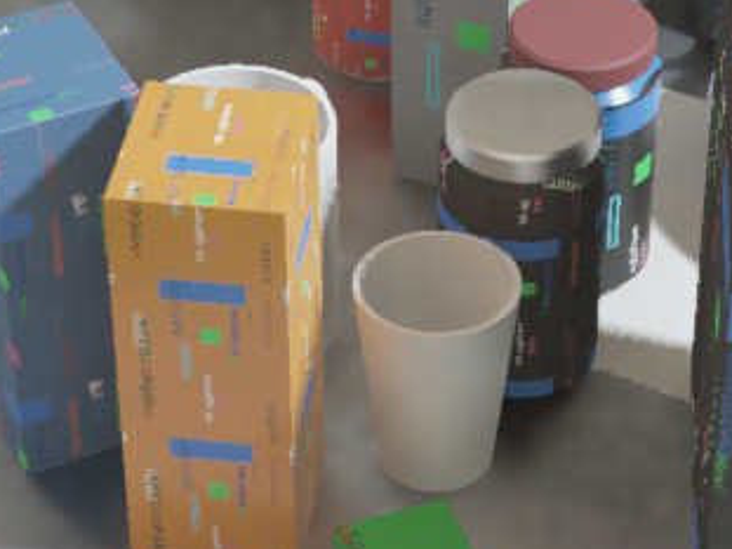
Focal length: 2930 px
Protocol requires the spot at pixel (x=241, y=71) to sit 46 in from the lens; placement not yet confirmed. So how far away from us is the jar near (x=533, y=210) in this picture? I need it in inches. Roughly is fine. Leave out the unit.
49
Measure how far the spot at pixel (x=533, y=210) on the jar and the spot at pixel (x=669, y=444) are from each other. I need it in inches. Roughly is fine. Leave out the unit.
5
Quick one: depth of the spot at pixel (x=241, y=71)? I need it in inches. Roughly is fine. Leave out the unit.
52
